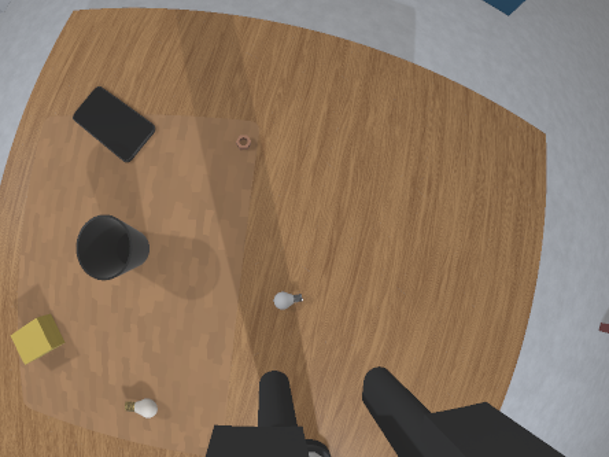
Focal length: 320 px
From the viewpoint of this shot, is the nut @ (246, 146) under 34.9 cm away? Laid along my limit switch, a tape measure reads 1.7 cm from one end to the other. nope
